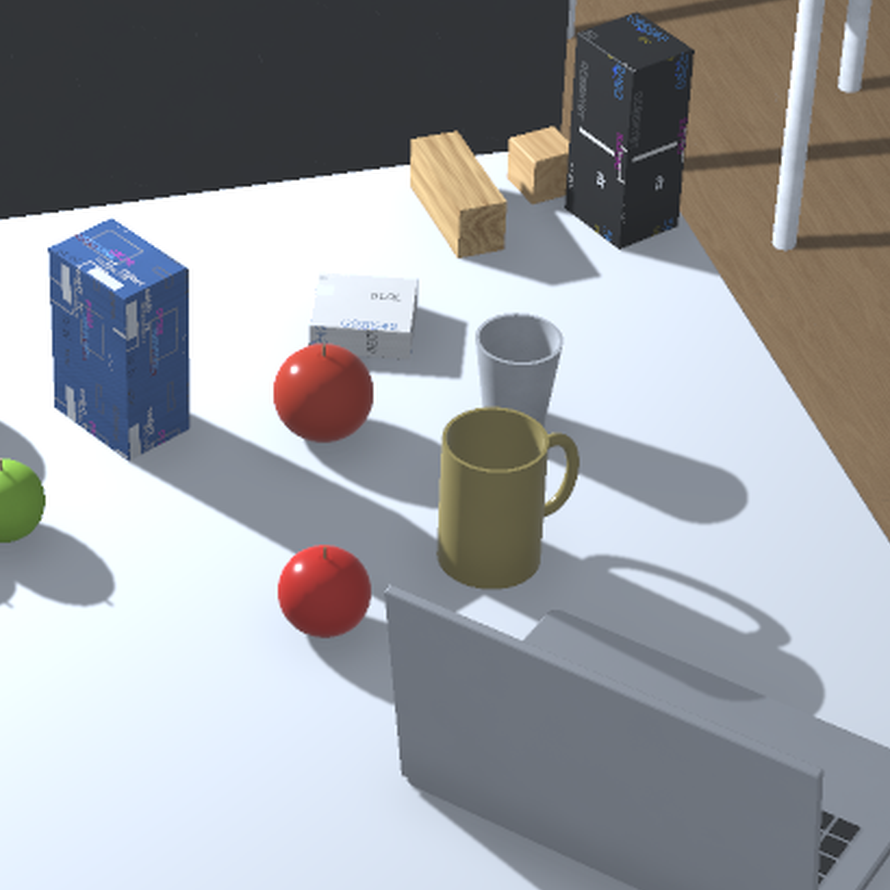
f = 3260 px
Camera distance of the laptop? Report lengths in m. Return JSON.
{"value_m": 2.09}
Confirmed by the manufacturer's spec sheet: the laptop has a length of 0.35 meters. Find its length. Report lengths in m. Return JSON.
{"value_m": 0.35}
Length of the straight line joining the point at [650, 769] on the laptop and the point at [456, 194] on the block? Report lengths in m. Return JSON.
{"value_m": 0.79}
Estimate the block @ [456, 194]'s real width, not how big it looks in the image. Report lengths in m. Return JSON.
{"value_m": 0.06}
